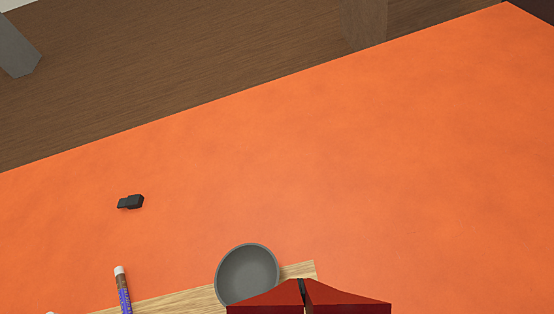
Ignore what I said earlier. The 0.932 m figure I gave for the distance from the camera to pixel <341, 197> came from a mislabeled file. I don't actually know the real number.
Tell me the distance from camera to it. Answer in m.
0.41

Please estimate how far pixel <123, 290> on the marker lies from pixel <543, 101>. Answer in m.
0.637

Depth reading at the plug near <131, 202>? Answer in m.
0.476

